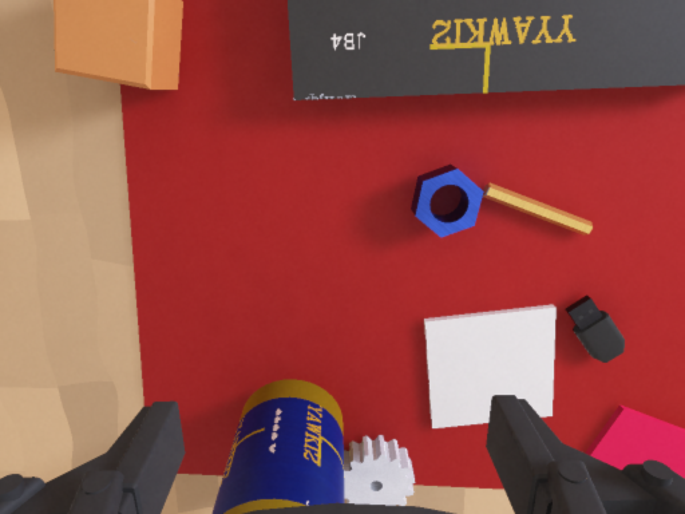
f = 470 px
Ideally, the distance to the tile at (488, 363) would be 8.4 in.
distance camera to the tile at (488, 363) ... 9.2 in
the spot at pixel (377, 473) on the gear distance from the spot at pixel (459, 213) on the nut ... 5.4 in
